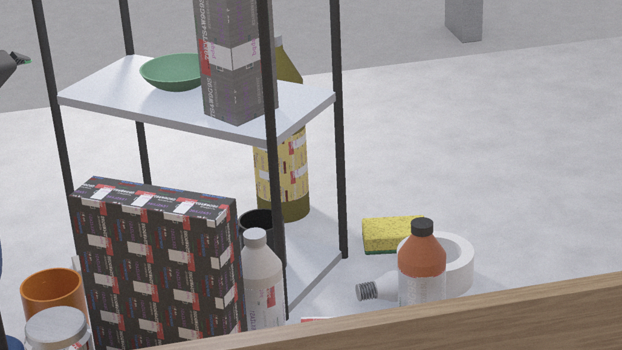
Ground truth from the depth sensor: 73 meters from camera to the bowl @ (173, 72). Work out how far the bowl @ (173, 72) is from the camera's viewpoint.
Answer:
That 73 meters doesn't fit this picture. I'd estimate 1.53 meters.
